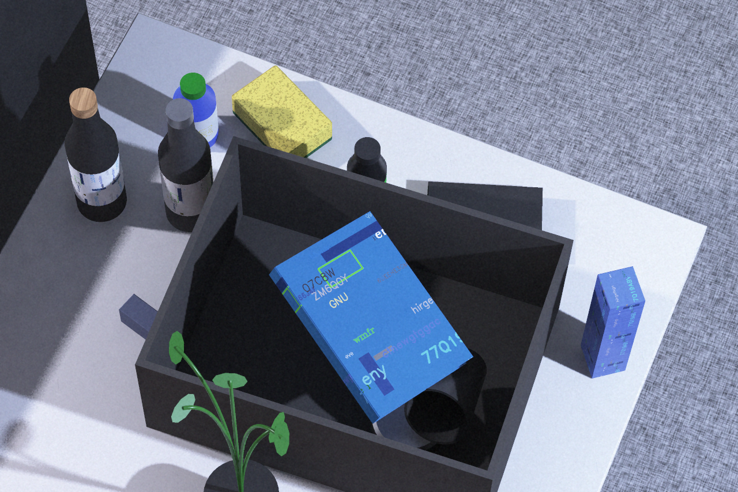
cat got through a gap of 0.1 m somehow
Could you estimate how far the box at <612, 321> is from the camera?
Approximately 2.4 m.
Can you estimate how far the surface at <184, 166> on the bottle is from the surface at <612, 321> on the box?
Approximately 0.51 m.
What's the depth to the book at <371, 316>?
Approximately 2.38 m.
